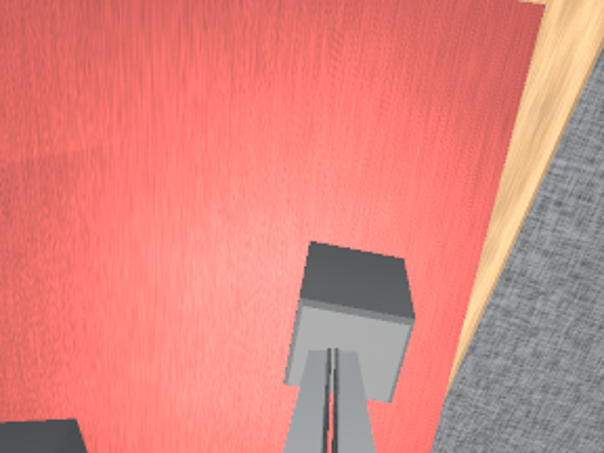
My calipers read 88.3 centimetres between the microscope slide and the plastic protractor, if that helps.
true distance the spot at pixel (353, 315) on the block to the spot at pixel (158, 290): 7.9 centimetres
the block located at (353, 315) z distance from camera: 14.6 centimetres
